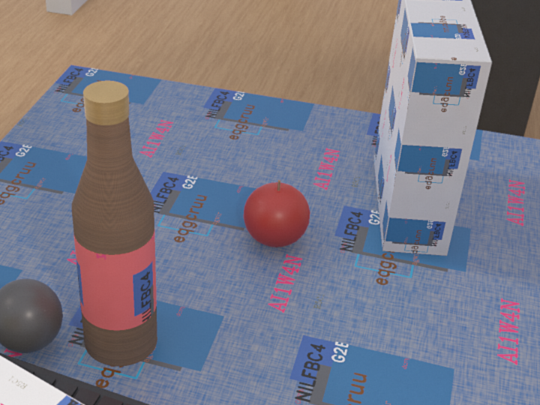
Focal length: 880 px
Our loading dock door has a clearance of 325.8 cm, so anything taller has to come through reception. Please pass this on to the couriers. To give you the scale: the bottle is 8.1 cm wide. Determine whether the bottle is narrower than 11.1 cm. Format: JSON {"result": true}
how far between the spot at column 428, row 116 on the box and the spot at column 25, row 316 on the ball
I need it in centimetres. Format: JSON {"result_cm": 50.7}
